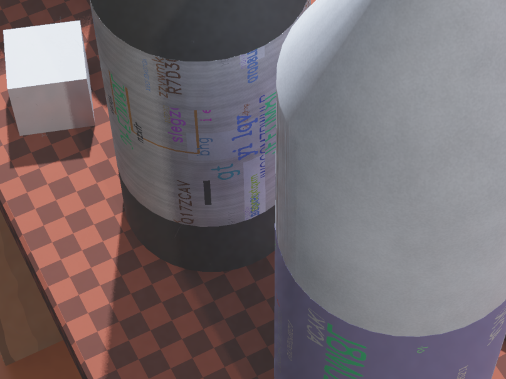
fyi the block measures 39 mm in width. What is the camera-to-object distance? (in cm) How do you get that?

Physical size = 3.9 cm (given)
Opposite edges: (6, 83), (88, 73)
Apparent size = sqrt((88 - 6)**2 + (83 - 73)**2) = 83 px
Focal length ~ 1280 px
Depth = focal length * physical size / apparent size = 1280 * 3.9 / 83 = 60.1 cm
